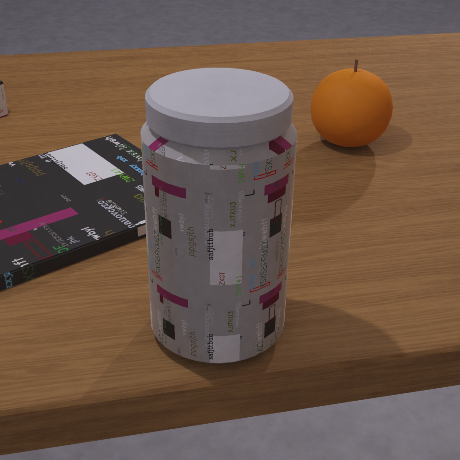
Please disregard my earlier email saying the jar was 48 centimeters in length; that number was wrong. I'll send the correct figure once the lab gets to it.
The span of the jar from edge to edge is 7 centimeters.
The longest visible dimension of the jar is 14.7 centimeters.
